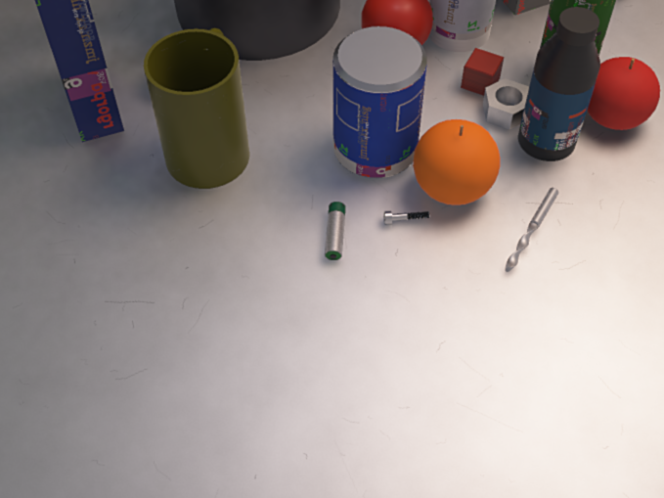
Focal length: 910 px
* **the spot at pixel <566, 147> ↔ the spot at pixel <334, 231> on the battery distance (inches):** 8.5
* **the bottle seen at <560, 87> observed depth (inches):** 28.5
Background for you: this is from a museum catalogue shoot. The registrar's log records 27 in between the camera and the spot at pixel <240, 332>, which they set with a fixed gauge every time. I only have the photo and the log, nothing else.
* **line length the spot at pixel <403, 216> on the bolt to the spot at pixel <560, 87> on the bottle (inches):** 6.2
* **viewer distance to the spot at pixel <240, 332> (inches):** 27
